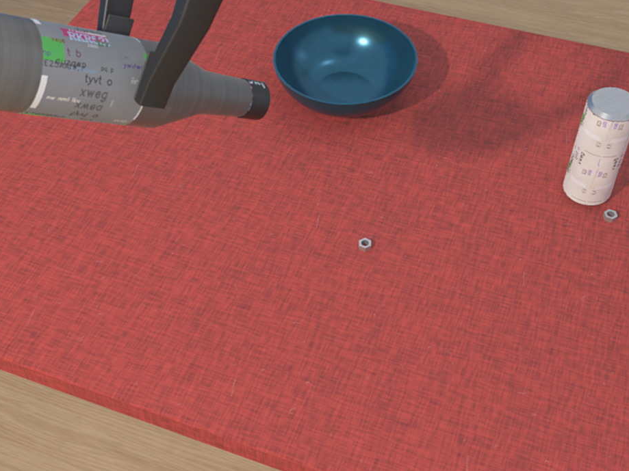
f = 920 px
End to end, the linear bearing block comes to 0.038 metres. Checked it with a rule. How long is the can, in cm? 13.7
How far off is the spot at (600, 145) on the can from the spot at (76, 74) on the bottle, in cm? 60.7
